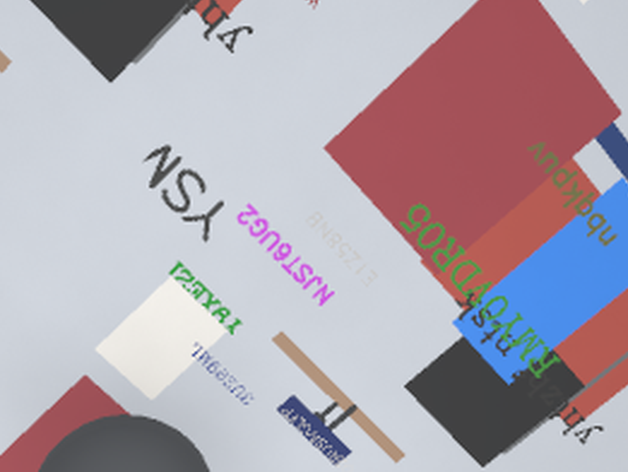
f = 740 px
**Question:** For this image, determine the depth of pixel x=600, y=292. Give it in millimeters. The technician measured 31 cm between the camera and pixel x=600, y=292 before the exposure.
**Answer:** 310 millimetres

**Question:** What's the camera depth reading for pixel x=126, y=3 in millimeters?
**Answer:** About 265 millimetres

